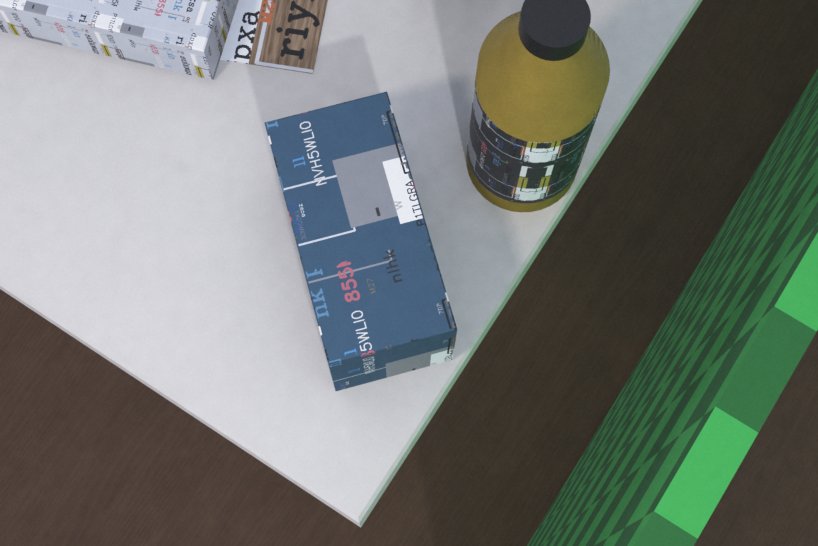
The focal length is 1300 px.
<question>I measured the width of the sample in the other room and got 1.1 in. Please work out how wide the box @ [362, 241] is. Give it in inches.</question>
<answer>2.5 in</answer>
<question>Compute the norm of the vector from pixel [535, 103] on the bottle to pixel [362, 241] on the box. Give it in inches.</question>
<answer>My estimate is 4.3 in.</answer>
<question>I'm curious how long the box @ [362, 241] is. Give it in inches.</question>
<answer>It measures roughly 5.6 in.</answer>
